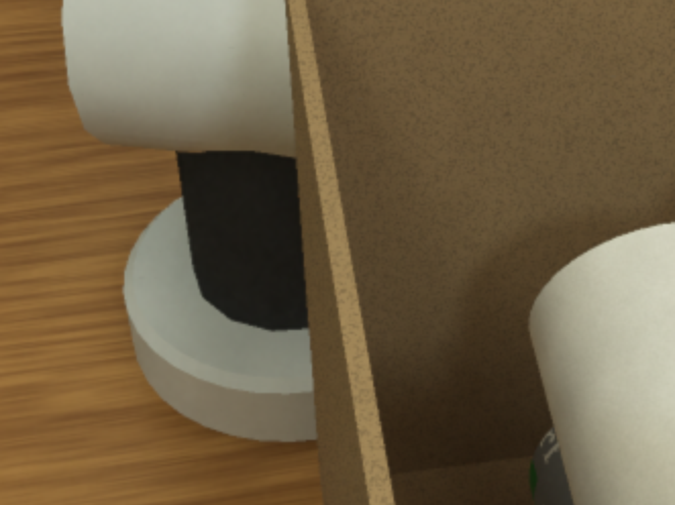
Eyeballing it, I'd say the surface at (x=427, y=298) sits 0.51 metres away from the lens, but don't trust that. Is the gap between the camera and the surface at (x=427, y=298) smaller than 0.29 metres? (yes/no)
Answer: No.
